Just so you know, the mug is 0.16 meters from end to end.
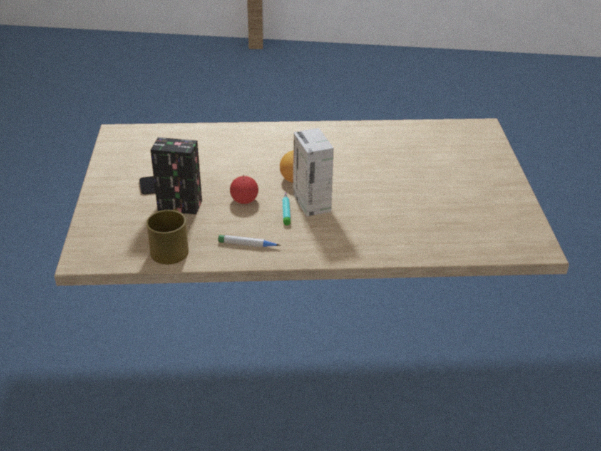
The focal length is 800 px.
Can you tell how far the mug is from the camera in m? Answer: 2.28
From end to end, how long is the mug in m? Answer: 0.16
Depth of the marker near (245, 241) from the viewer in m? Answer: 2.38
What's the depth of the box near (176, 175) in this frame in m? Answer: 2.44
